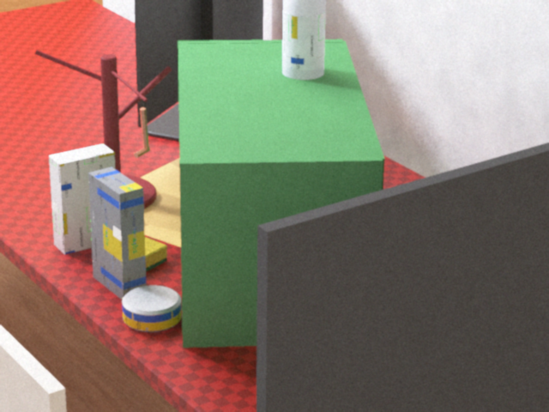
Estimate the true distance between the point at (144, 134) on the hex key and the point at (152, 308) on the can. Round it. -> 1 foot
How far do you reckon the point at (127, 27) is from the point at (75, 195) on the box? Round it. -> 4 feet
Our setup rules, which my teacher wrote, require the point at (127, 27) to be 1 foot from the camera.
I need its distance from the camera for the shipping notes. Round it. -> 11 feet
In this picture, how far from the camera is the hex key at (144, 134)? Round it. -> 8 feet
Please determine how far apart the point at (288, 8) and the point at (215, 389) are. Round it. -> 2 feet
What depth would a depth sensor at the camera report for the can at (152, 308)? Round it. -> 7 feet
